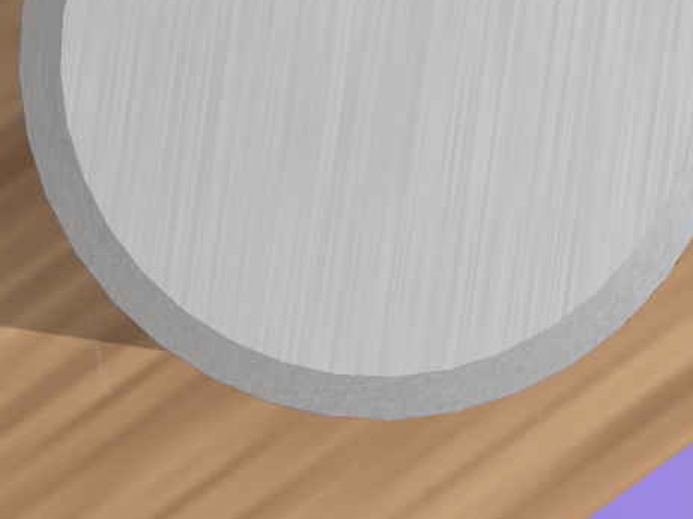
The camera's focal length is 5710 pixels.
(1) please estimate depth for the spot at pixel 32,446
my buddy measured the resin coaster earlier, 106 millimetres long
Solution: 642 millimetres
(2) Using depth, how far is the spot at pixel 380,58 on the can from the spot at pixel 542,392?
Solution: 128 millimetres
